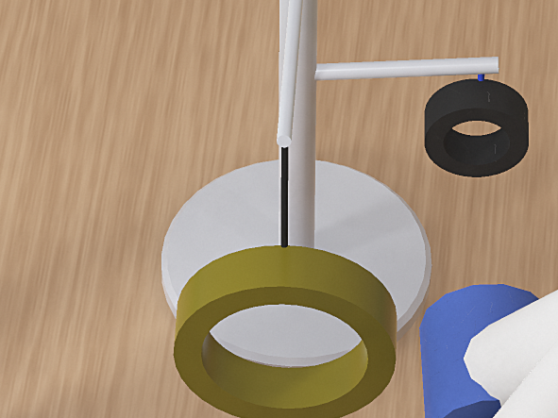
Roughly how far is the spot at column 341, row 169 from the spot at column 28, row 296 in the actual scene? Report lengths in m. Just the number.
0.18
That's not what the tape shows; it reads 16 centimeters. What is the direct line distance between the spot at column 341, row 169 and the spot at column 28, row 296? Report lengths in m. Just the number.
0.16
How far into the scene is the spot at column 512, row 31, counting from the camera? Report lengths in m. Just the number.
1.92
